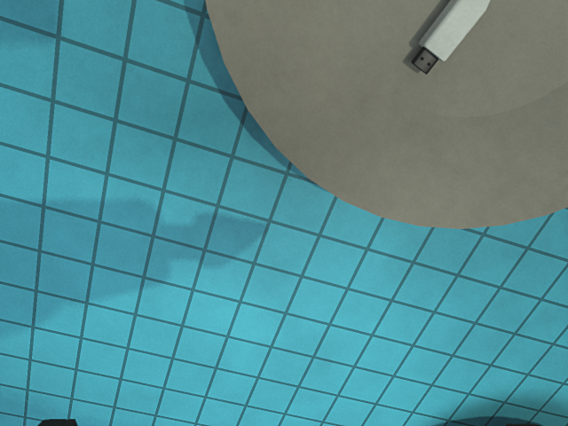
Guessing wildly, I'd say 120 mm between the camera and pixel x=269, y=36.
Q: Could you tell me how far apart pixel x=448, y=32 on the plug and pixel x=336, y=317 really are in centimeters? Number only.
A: 15
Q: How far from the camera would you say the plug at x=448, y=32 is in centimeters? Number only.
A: 15.3
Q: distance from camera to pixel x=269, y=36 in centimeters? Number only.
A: 15.1
